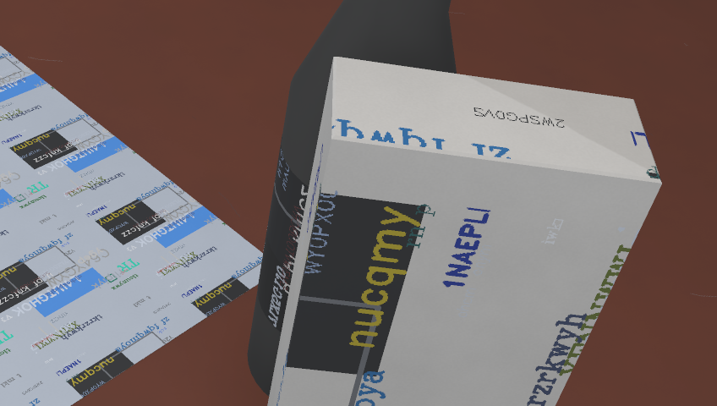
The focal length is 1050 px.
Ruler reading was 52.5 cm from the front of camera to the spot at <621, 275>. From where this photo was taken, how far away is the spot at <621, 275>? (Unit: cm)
52.5
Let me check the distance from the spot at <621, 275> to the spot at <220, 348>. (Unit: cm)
20.6
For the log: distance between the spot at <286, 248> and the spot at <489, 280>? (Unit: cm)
9.1
